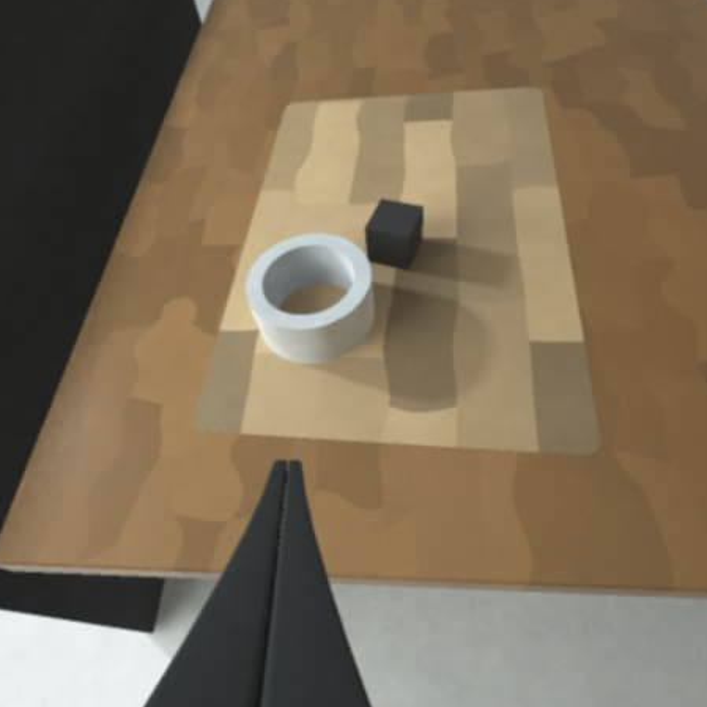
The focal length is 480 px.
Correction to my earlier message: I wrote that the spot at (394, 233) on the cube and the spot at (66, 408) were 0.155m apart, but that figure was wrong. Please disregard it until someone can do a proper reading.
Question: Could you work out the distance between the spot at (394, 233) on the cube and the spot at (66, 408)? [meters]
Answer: about 0.32m

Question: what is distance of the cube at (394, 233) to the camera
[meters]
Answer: about 0.424m

